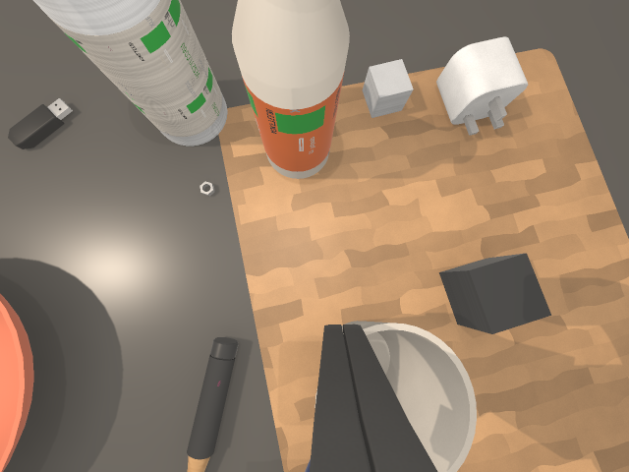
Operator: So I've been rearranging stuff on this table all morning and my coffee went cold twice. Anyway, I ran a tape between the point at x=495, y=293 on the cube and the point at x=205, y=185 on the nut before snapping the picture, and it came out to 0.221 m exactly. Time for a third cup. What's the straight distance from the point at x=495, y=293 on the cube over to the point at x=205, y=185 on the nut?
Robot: From the point at x=495, y=293 on the cube to the point at x=205, y=185 on the nut it is 0.221 m.
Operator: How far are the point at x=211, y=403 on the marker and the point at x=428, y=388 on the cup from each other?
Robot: Measured in 3D, the distance from the point at x=211, y=403 on the marker to the point at x=428, y=388 on the cup is 0.137 m.
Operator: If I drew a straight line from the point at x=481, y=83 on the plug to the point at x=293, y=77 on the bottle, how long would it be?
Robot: Measured point to point, the point at x=481, y=83 on the plug and the point at x=293, y=77 on the bottle are 0.158 m apart.
